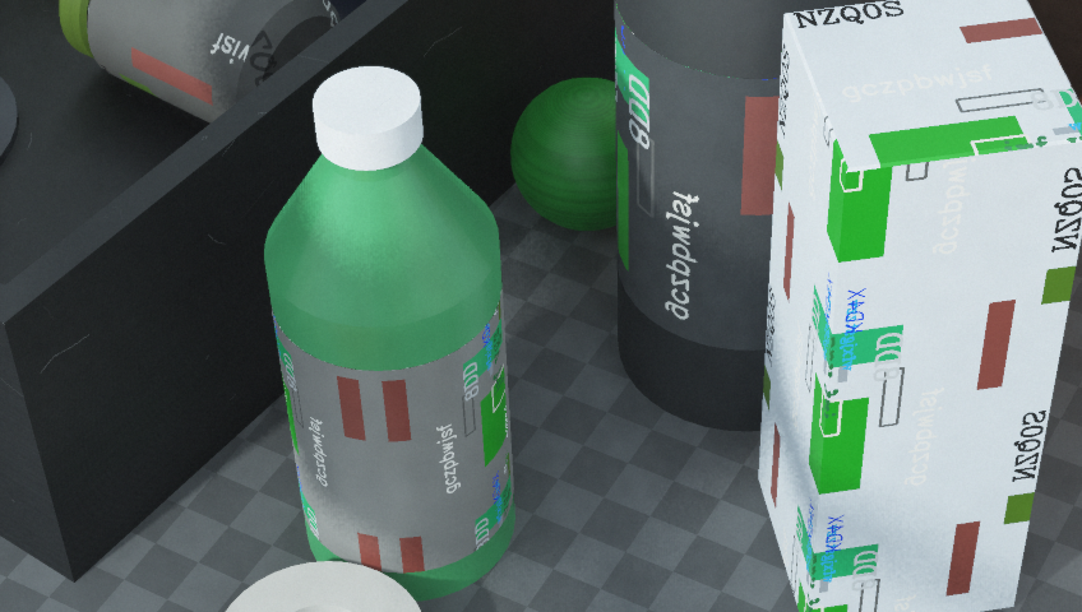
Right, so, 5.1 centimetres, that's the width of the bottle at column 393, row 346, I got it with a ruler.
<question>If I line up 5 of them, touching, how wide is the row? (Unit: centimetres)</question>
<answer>25.5 centimetres.</answer>
